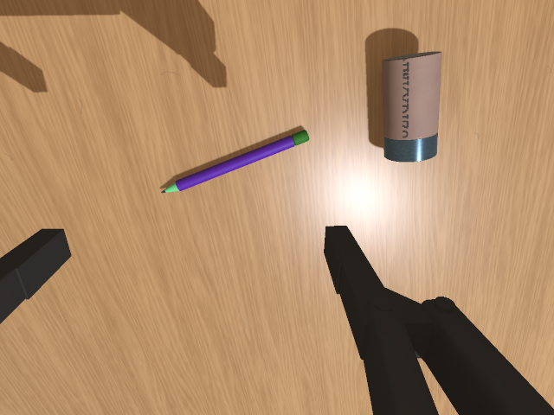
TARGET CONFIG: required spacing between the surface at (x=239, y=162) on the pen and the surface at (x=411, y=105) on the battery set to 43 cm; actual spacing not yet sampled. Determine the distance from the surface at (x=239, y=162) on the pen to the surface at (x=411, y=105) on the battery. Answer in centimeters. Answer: Approx. 11.2 cm
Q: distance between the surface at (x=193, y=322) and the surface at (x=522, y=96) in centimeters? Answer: Approx. 30.4 cm
